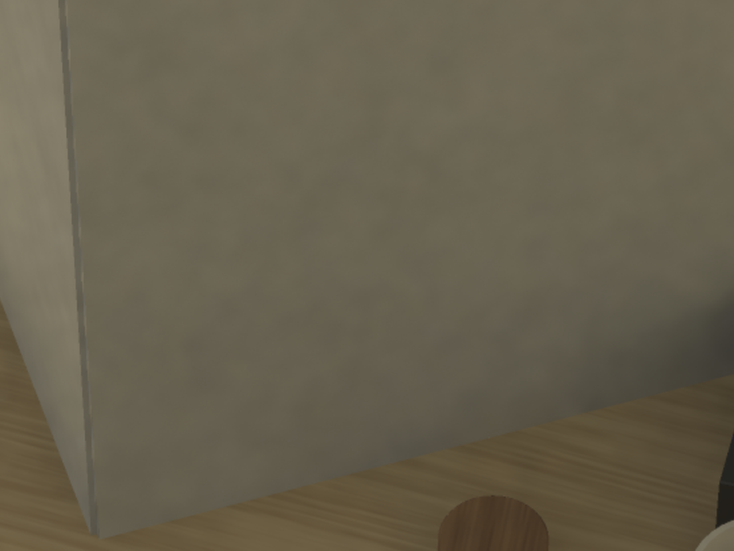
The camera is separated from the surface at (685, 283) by 246 cm.
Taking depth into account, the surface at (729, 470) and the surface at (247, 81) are 31 cm apart.
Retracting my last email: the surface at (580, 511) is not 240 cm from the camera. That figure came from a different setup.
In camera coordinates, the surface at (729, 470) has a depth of 240 cm.
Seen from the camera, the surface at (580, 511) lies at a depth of 247 cm.
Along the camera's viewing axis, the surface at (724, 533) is 236 cm out.
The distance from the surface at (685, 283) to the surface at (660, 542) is 12 cm.
